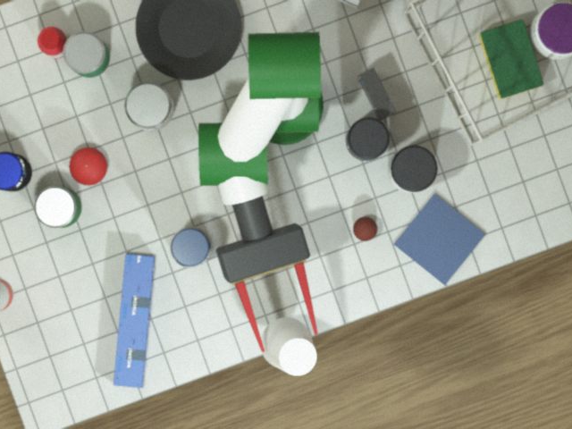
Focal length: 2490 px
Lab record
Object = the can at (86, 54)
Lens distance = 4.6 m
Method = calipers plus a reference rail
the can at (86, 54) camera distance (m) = 4.6
